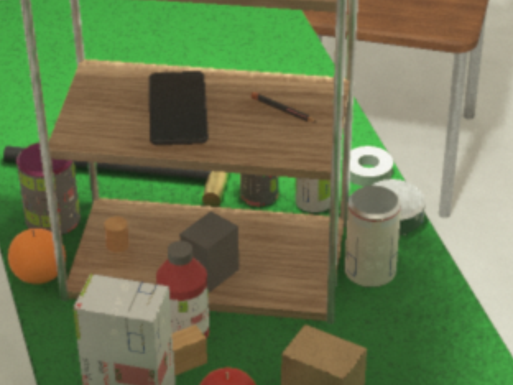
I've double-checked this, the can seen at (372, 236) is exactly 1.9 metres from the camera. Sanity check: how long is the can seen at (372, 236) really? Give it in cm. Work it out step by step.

Depth = 190.0 cm (given)
Edge pixels: (368, 287), (375, 186)
Span in pixels = sqrt((375 - 368)^2 + (287 - 186)^2) = 101 px
Focal length: about 1470 px
Actual span = depth * span in pixels / focal length = 190.0 * 101 / 1470 = 13.1 cm
